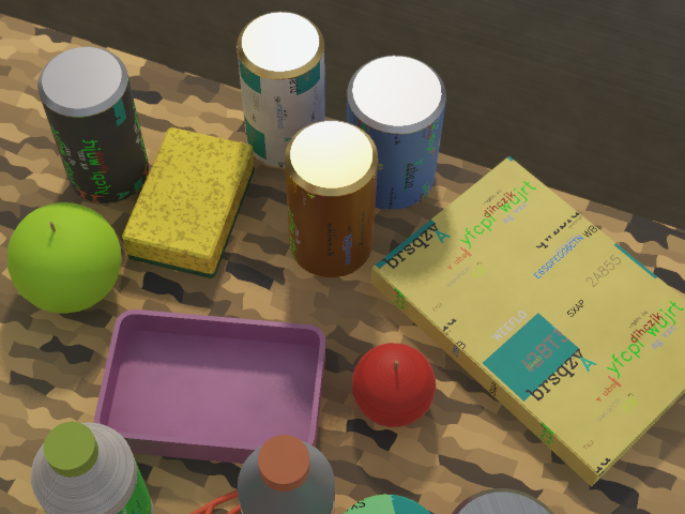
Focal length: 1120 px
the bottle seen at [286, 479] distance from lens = 64.4 cm.
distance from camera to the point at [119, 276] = 87.6 cm.
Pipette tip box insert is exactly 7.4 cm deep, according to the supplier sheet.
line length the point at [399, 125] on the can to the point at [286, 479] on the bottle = 29.2 cm.
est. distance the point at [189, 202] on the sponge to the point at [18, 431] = 21.3 cm.
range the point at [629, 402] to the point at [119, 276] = 39.7 cm.
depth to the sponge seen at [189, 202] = 87.4 cm.
